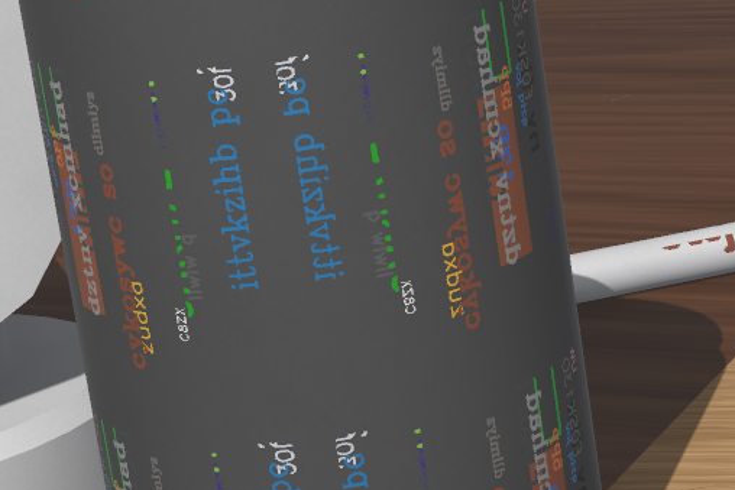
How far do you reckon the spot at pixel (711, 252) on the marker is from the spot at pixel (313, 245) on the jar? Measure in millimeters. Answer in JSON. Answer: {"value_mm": 251}
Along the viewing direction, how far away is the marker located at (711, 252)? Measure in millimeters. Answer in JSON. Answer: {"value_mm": 763}
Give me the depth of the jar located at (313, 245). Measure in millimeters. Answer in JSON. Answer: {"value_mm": 528}
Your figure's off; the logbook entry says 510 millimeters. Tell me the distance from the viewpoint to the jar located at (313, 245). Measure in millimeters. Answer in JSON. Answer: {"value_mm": 510}
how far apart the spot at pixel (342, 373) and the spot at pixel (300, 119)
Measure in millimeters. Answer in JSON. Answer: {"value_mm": 42}
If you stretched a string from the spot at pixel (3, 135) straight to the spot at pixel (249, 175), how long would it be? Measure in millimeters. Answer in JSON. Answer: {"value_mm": 92}
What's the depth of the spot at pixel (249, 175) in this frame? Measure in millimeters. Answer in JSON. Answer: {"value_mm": 508}
